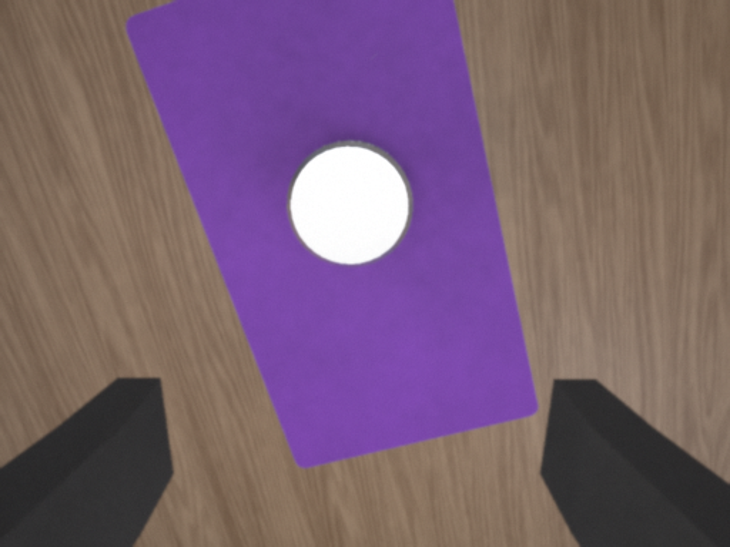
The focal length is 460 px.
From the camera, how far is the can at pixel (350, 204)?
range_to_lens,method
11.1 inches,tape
11.1 inches.
